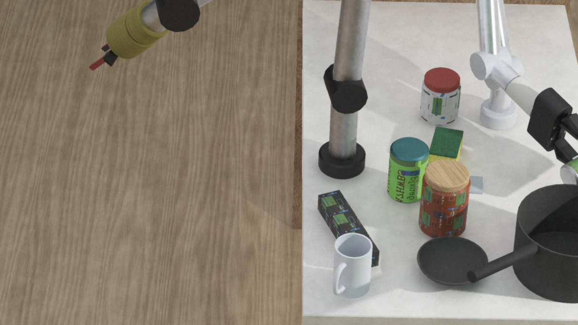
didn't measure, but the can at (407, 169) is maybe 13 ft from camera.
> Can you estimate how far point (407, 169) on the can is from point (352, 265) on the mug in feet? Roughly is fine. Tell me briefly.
roughly 1 ft
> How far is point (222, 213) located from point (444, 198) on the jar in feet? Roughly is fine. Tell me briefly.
Estimated: 4 ft.
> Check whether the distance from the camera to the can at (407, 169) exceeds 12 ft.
No
